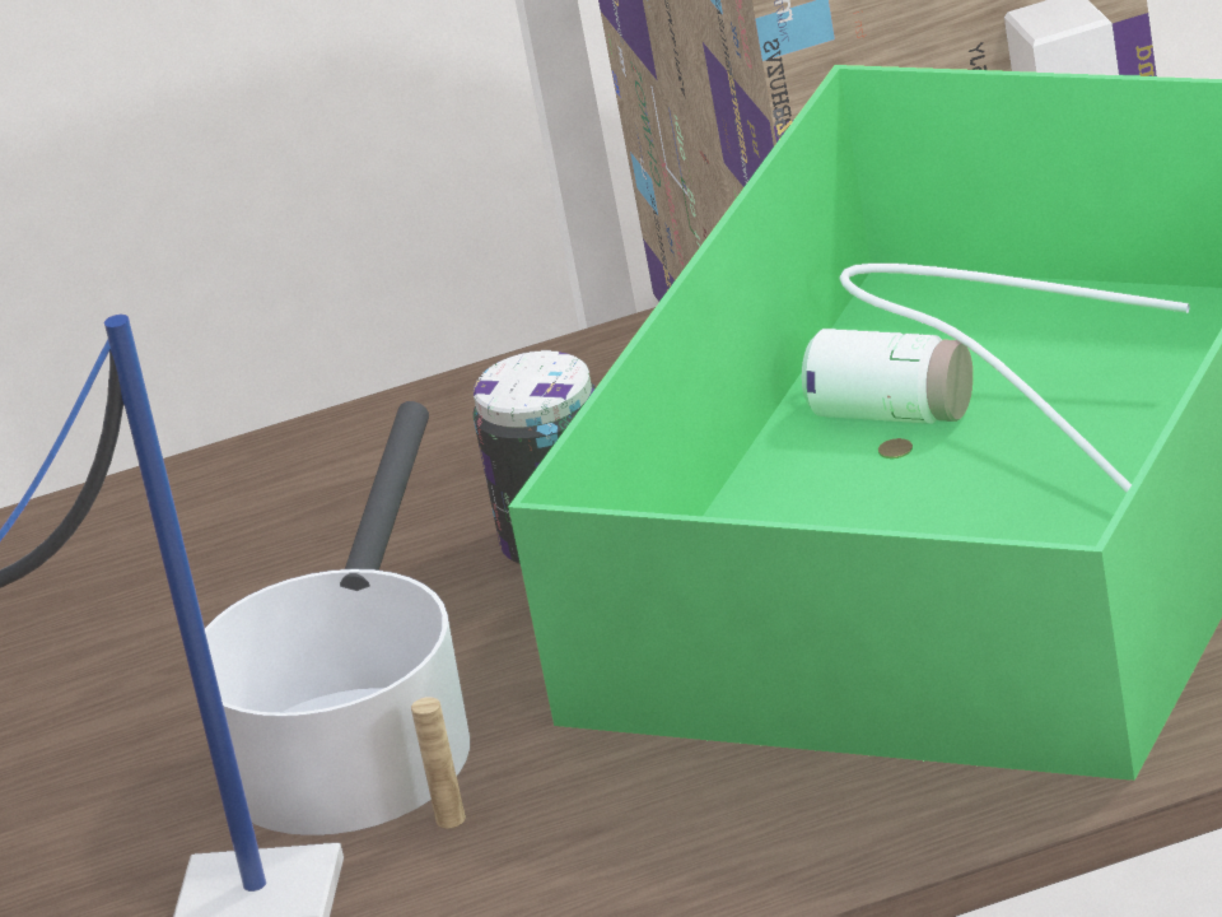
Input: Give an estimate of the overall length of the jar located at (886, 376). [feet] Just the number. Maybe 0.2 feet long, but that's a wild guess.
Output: 0.4
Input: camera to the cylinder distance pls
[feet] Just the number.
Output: 11.3
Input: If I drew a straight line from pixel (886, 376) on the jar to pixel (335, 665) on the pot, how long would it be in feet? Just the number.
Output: 1.5
